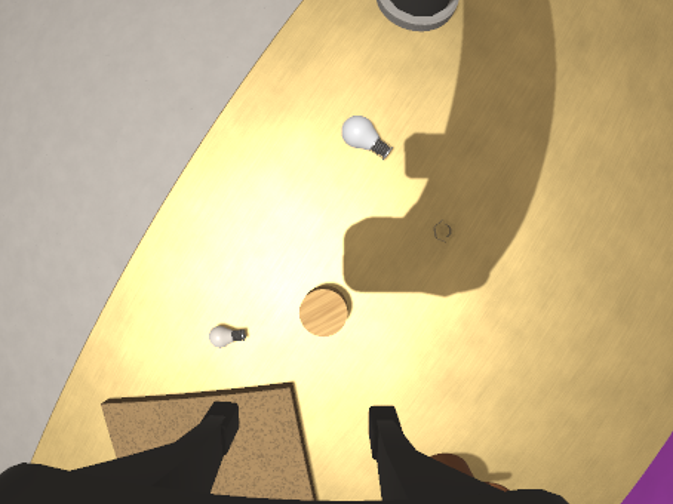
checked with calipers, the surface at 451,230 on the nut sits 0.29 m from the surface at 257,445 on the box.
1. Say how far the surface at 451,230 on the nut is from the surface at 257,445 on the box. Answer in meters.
0.29 m
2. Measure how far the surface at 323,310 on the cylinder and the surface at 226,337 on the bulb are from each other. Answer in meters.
~0.102 m
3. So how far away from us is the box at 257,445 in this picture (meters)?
~0.438 m
